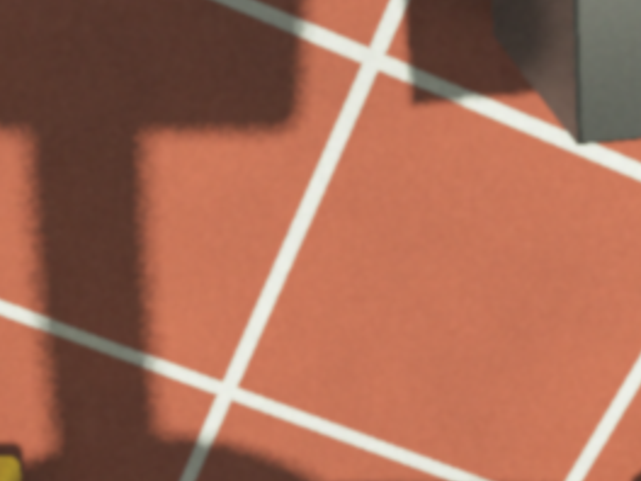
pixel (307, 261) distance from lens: 12 centimetres
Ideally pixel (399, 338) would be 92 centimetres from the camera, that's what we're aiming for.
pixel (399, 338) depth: 13 centimetres
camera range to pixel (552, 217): 12 centimetres
